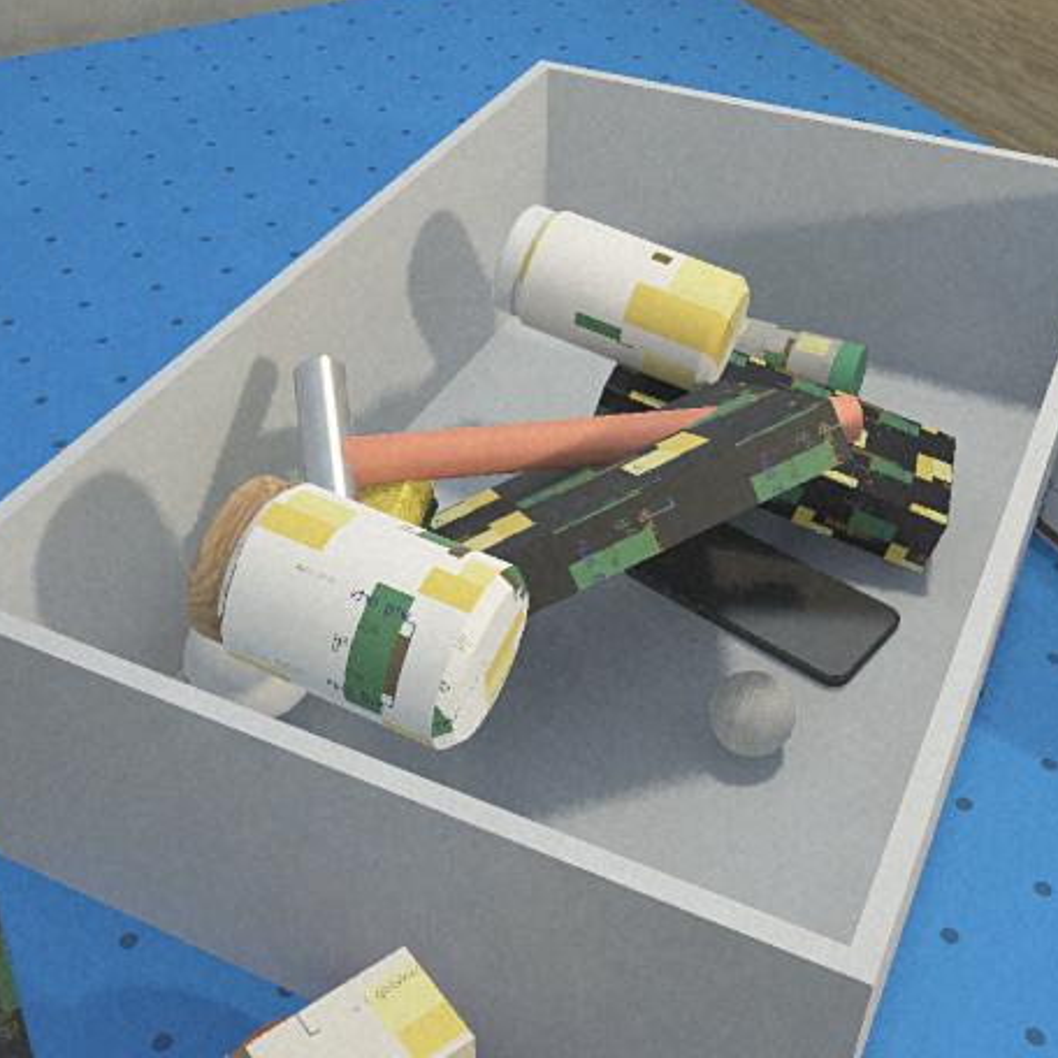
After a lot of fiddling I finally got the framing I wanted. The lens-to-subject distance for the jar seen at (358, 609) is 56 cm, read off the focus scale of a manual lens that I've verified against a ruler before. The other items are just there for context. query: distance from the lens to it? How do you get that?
Distance = 56.0 cm, as given
No estimate is needed, so the answer is 56.0 cm.
